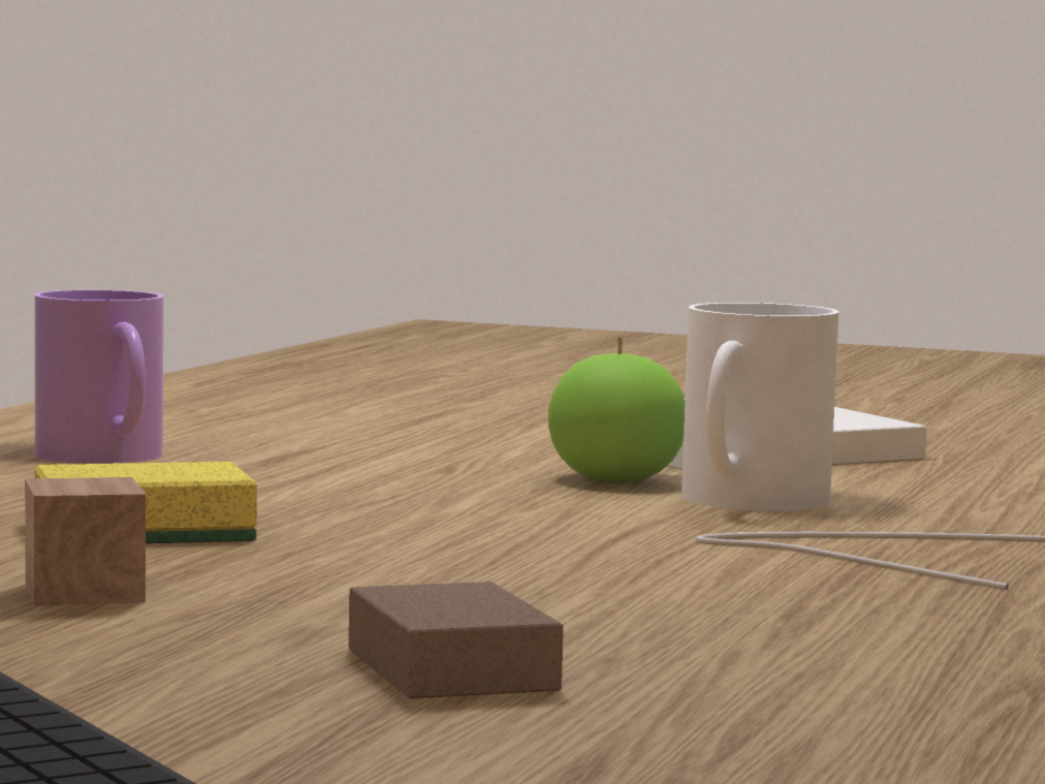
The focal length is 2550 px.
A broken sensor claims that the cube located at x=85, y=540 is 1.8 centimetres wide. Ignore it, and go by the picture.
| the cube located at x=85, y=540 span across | 5.3 centimetres |
